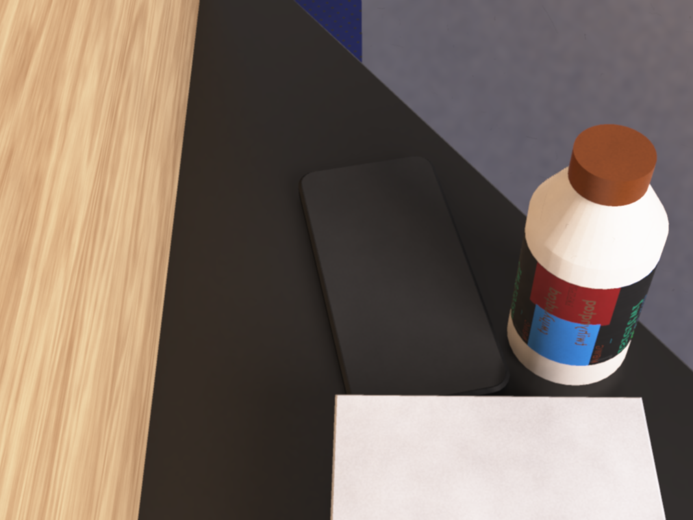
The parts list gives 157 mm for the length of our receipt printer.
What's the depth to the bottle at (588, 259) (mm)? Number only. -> 362
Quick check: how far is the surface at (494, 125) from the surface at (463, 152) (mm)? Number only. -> 85
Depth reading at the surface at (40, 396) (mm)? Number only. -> 271
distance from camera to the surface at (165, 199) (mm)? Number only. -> 471
